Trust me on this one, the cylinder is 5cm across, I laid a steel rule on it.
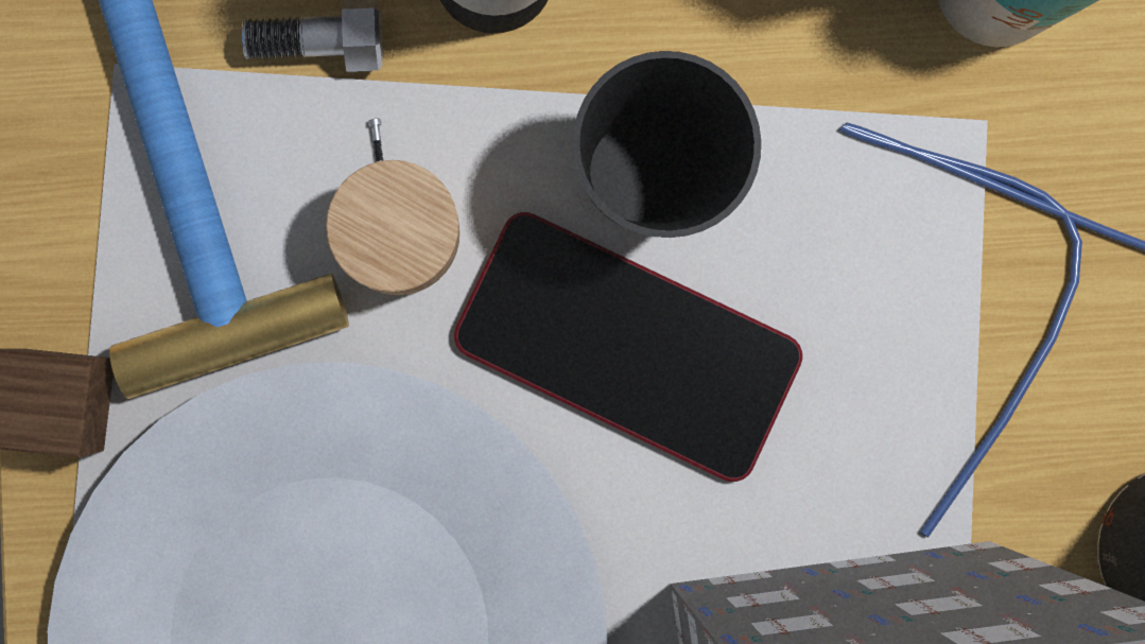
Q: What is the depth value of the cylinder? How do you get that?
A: Real size = 5.0 cm (your figure)
Edges: (326, 227), (458, 227)
Size in the image = 458 - 326 = 132 px
Focal length ~ 1440 px
Distance from the camera = focal length * real size / size in the image = 1440 * 5.0 / 132 = 54.5 cm
